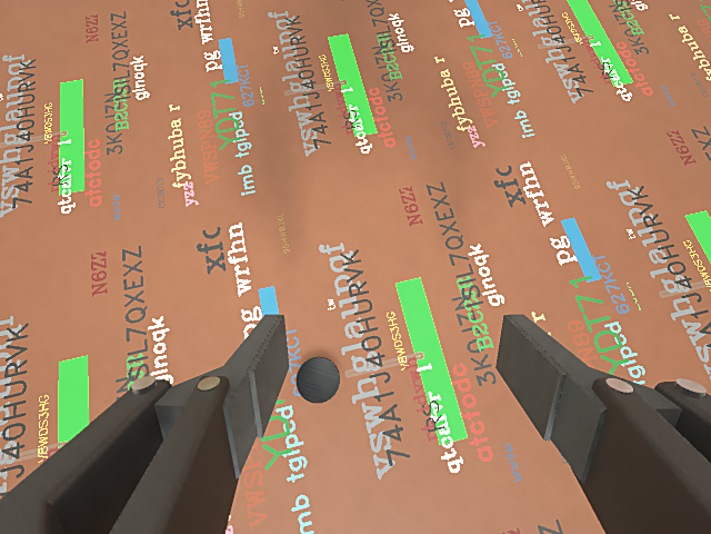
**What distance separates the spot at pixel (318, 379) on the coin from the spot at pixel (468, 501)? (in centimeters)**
around 8.3 centimeters

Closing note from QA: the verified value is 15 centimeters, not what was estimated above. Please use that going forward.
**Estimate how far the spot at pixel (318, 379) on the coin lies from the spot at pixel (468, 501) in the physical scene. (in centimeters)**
15 centimeters

